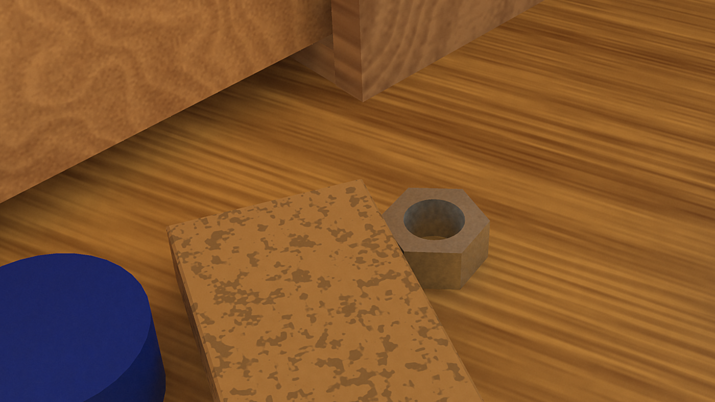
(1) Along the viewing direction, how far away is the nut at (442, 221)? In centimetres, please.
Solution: I'd estimate 30.1 cm.
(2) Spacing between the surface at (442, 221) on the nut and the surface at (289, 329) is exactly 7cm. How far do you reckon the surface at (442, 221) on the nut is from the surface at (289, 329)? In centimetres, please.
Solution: I get 7 cm.
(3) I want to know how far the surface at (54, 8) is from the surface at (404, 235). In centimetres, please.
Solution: It comes to 11.3 cm.
